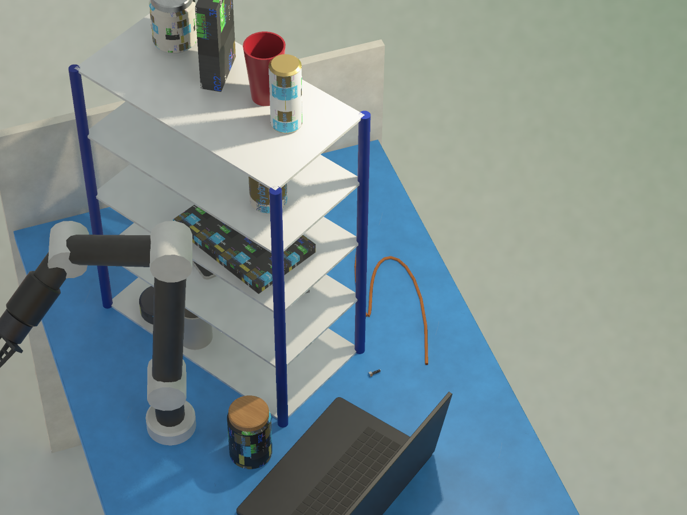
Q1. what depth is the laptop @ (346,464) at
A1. 10.7 feet

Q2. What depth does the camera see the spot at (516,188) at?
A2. 15.8 feet

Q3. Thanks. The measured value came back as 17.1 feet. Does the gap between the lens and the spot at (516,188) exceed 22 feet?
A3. no

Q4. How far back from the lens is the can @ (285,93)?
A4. 10.2 feet

